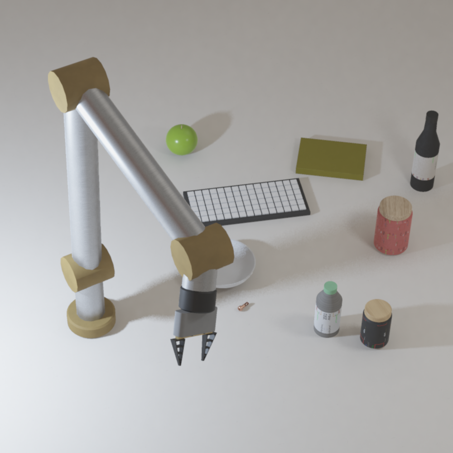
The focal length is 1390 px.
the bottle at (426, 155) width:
0.06 metres.
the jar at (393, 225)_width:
0.08 metres.
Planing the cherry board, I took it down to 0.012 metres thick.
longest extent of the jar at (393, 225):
0.15 metres.
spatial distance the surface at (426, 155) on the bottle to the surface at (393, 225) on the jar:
0.26 metres.
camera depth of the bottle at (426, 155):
3.45 metres.
